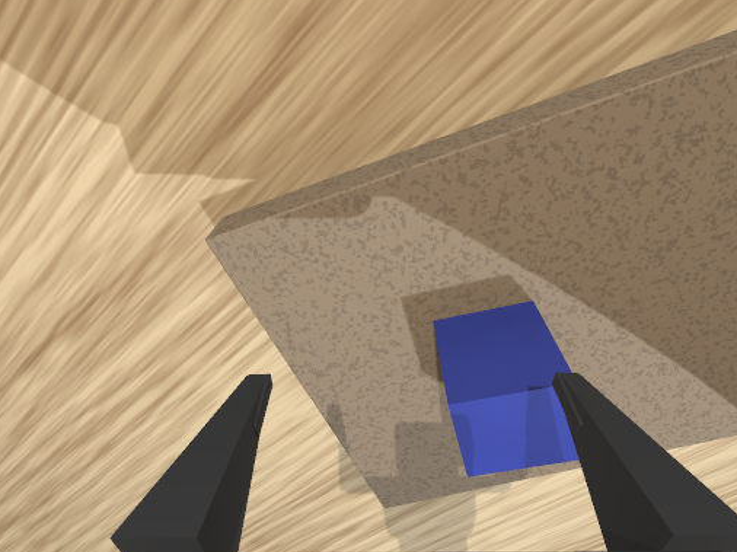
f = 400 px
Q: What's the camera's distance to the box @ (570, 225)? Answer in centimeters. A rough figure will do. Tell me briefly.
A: The box @ (570, 225) sits about 17 cm away.
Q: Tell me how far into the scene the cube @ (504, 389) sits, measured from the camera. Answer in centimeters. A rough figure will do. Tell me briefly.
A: That's 16 cm.
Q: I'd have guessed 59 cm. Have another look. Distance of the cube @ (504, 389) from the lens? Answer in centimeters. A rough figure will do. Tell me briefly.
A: Around 16 cm.
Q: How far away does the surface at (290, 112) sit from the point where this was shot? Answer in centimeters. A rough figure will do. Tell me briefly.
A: 17 cm from the camera.
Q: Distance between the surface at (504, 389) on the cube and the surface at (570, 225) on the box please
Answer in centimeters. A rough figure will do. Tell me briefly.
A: It comes to 7 cm.
